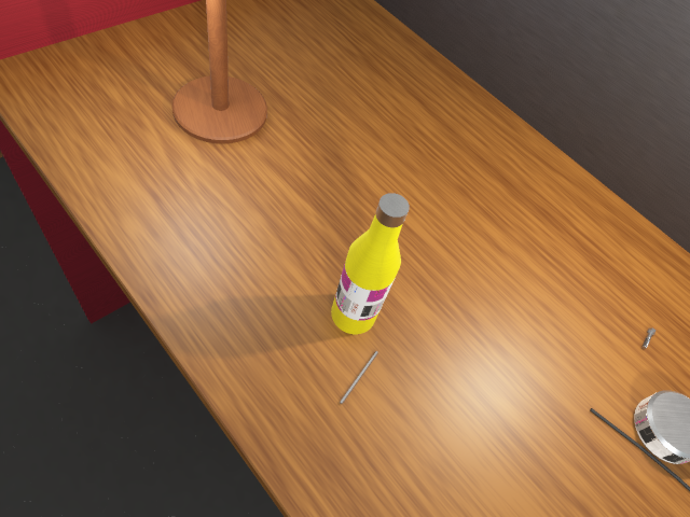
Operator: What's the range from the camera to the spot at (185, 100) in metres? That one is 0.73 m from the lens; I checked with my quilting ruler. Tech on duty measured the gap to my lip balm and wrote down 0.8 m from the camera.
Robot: 0.73
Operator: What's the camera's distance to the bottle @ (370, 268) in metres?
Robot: 0.49
